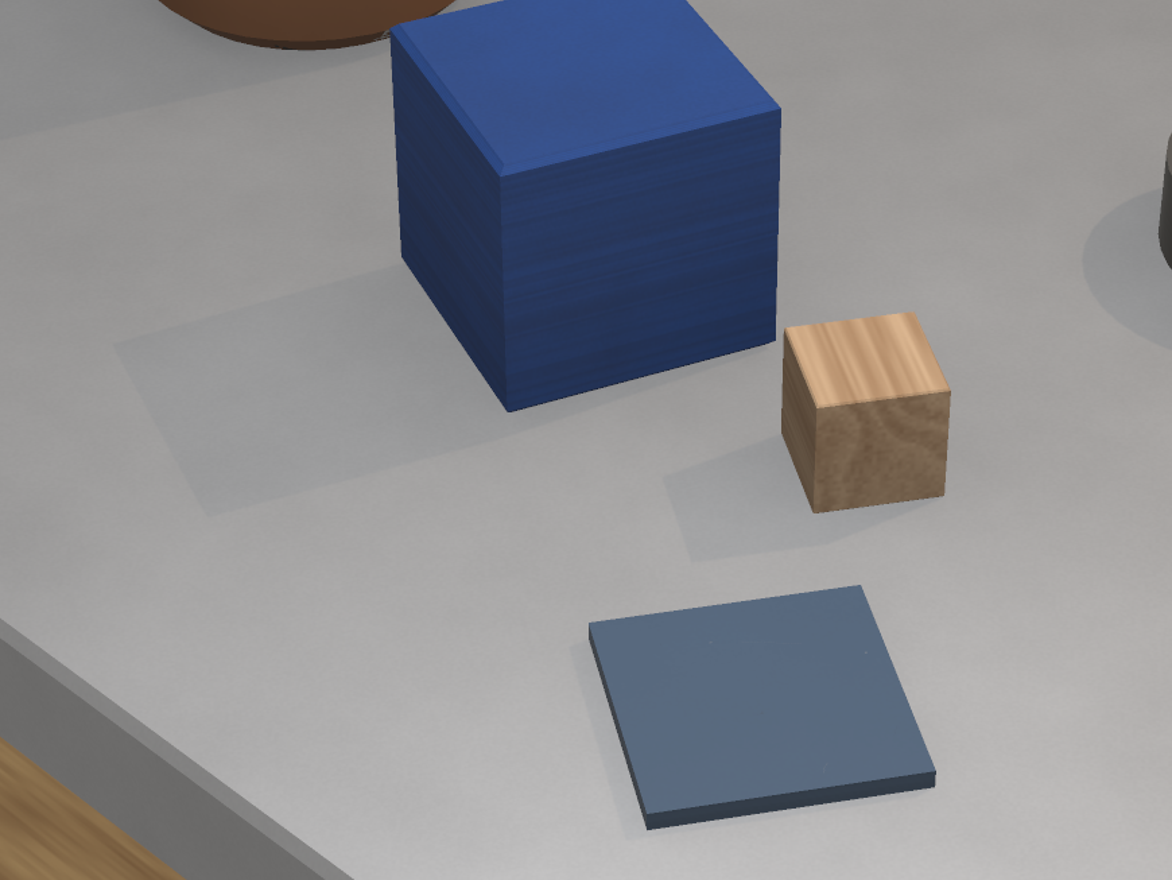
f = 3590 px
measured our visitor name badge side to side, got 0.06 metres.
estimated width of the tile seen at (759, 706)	0.05 metres.
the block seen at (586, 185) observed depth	0.65 metres.
